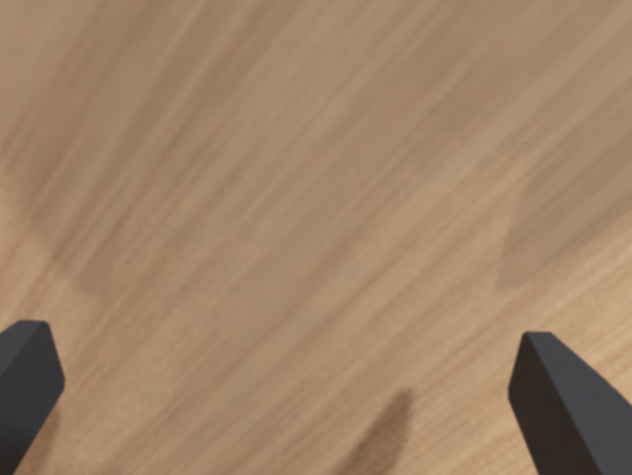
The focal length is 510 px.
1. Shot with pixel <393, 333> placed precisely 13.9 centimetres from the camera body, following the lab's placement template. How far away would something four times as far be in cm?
55.6
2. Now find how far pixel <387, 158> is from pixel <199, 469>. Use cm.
11.7
